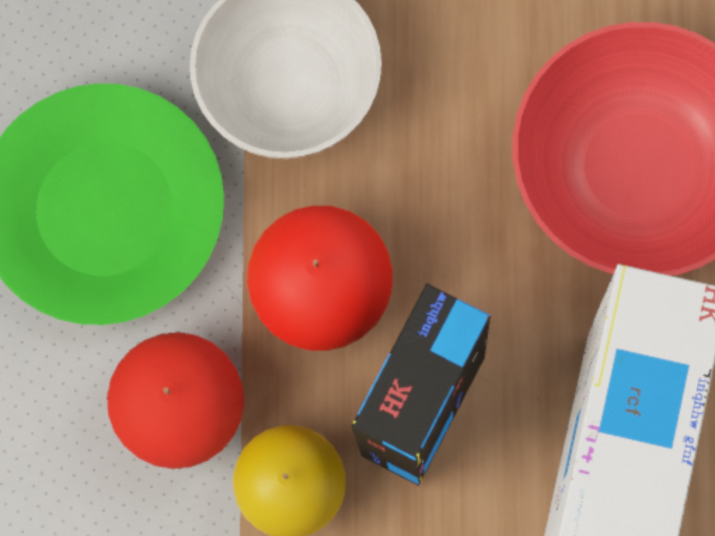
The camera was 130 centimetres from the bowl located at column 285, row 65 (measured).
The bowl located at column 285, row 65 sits 130 centimetres from the camera.
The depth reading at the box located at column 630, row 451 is 104 centimetres.
